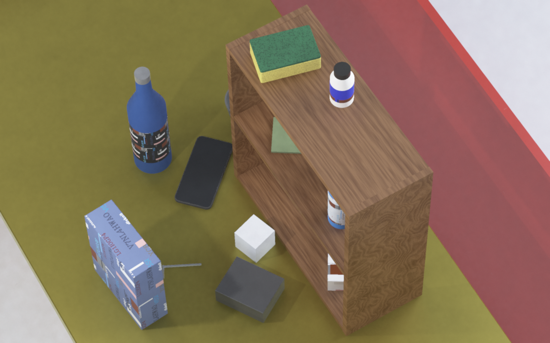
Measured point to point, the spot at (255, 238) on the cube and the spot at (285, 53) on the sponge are 46 centimeters apart.
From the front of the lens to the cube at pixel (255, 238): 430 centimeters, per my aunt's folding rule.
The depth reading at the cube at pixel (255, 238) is 430 centimeters.
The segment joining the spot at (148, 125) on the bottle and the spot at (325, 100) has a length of 50 centimeters.
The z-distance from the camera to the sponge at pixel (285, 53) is 397 centimeters.
